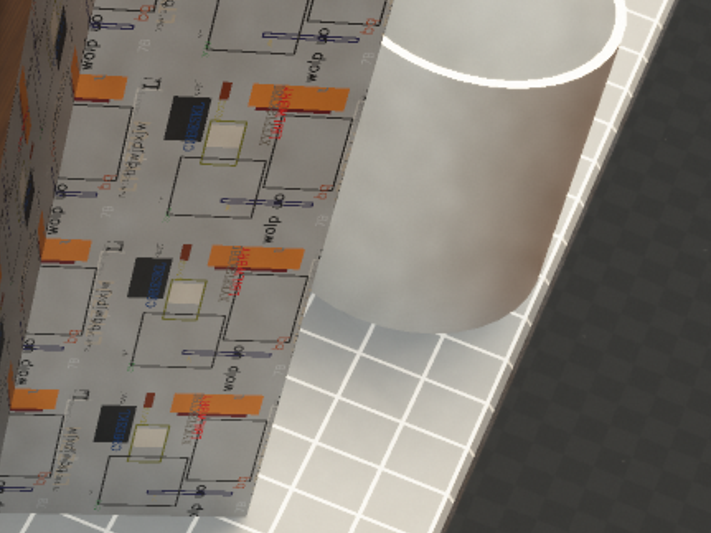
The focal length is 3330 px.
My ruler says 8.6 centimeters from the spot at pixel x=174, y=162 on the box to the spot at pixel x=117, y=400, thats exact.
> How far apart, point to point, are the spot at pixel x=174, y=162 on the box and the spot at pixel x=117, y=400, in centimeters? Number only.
8.6
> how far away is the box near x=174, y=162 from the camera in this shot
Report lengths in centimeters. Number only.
81.9
